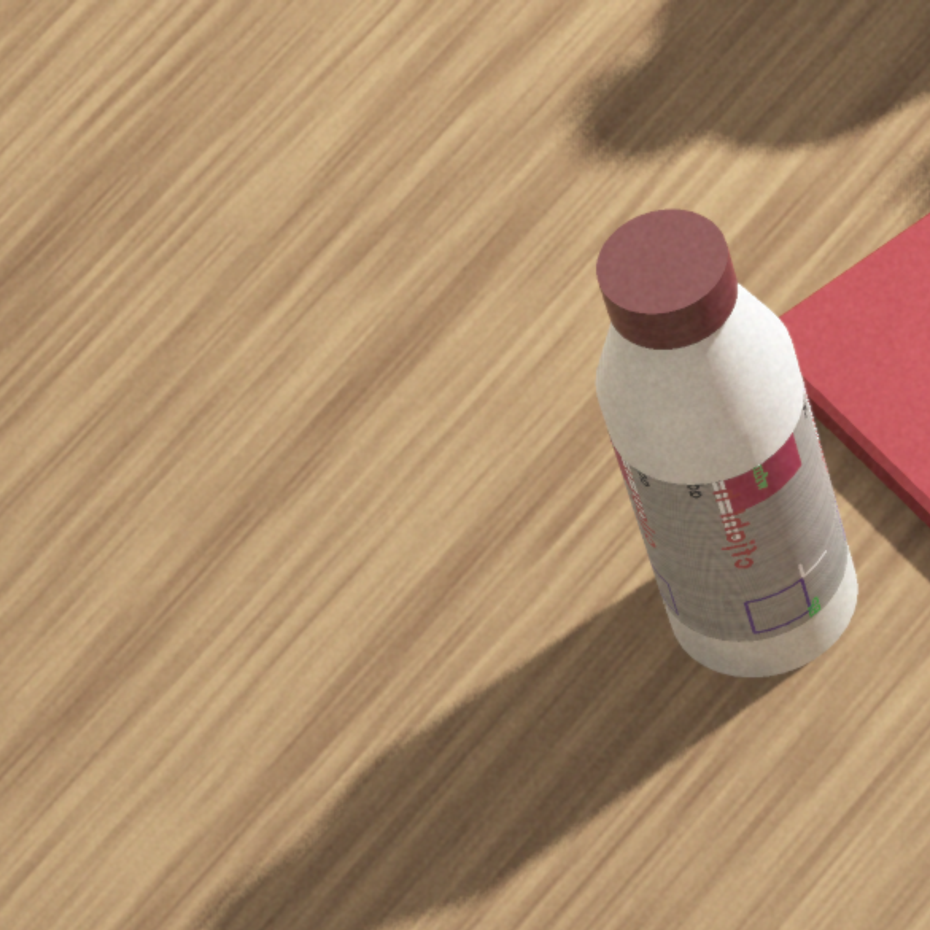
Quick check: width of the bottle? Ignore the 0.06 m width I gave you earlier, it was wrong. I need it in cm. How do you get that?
Depth ≈ 127.2 cm
Edge pixels: (622, 472), (812, 412)
Size in pixels = sqrt((812 - 622)^2 + (472 - 412)^2) = 199 px
Focal length ≈ 5550 px
Actual size = depth * size in pixels / focal length = 127.2 * 199 / 5550 = 4.6 cm
